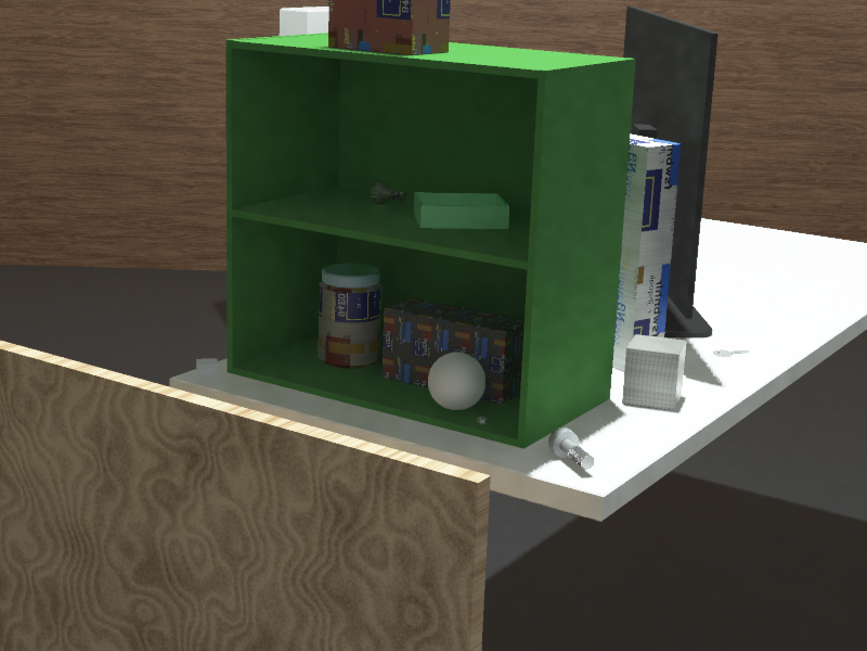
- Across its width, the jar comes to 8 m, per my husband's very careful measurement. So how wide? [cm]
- About 8 centimeters, going by the photo. Is 8 m a typo?
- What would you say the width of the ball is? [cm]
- 6 centimeters or so.
